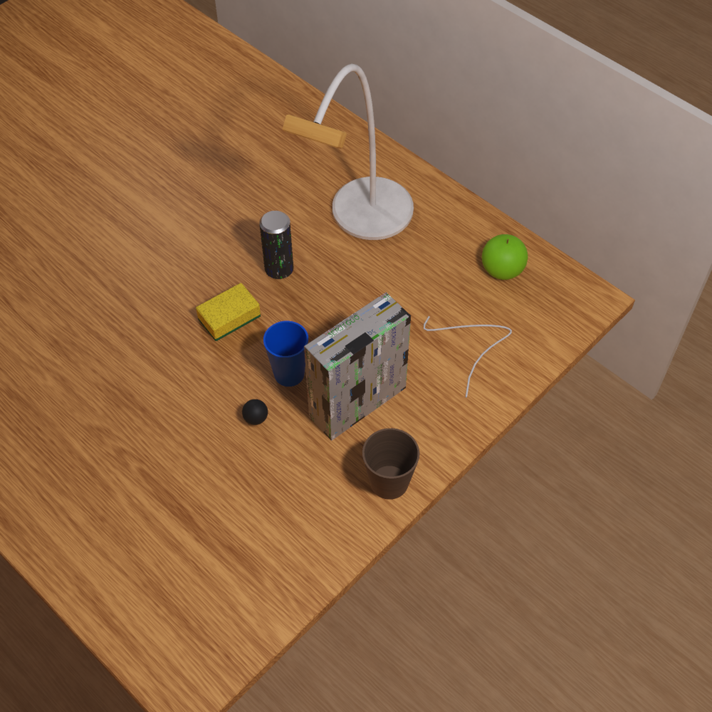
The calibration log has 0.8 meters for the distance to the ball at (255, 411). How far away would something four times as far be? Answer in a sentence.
That would be 3.2 meters.
